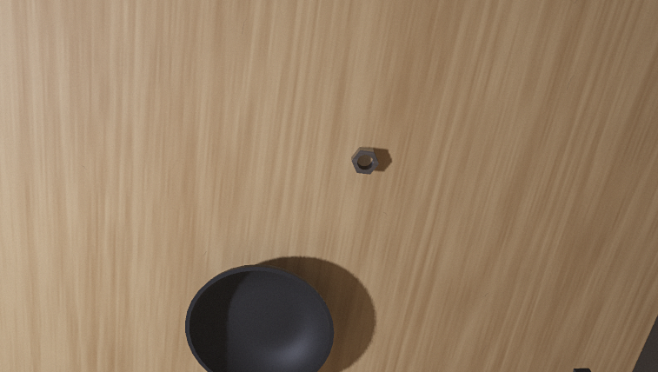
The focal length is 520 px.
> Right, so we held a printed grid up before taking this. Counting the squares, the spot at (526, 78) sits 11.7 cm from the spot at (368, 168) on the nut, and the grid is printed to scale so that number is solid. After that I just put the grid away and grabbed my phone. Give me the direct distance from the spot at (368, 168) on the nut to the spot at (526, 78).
11.7 cm
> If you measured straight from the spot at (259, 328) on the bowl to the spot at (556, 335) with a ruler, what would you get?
23 cm
